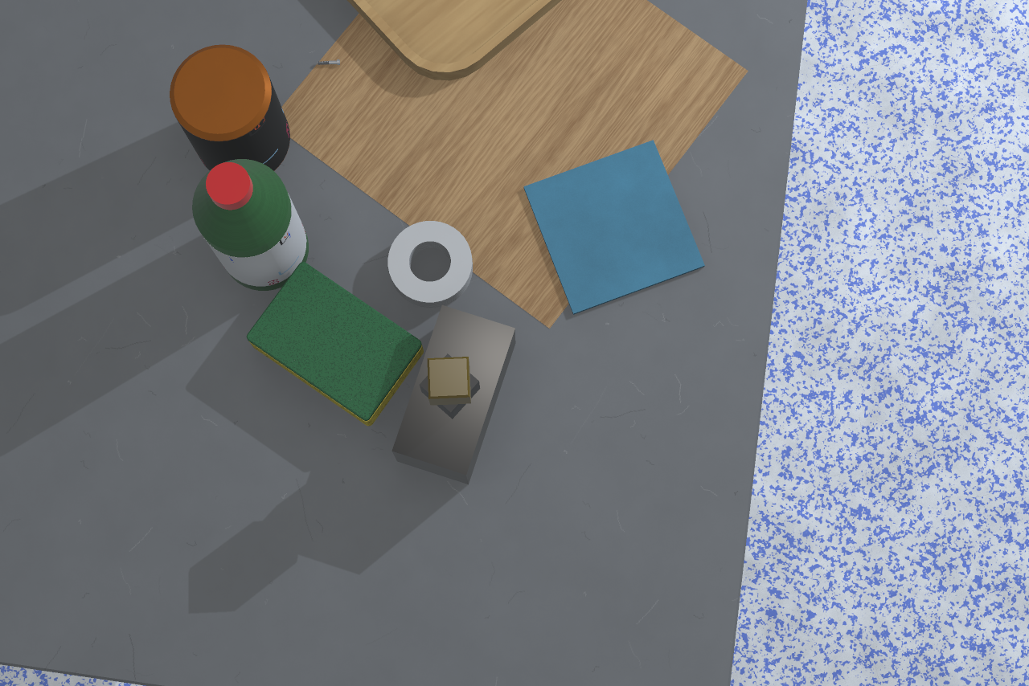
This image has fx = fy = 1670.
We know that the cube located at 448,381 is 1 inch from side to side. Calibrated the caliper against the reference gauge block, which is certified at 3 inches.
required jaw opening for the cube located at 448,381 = 1 inch.
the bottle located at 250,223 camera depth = 40 inches.
